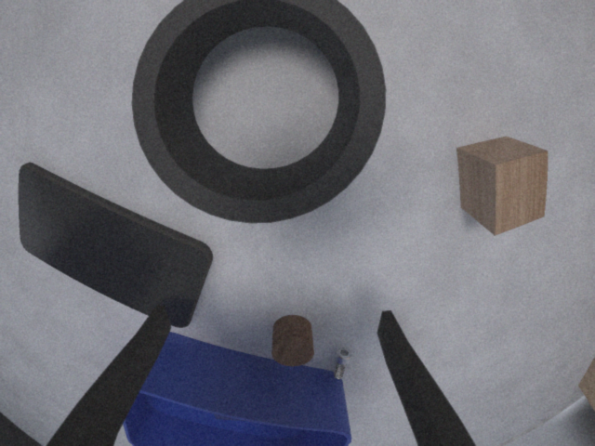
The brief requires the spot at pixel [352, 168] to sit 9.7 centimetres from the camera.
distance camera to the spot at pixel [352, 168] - 10.9 centimetres
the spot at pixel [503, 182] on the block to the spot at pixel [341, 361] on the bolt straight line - 16.9 centimetres
